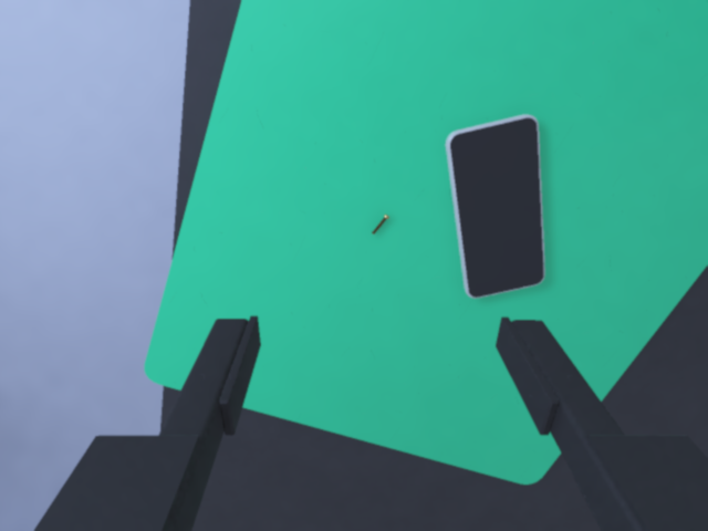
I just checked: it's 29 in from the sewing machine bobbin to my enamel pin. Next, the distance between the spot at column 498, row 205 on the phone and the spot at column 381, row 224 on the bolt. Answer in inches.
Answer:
About 3.8 in.
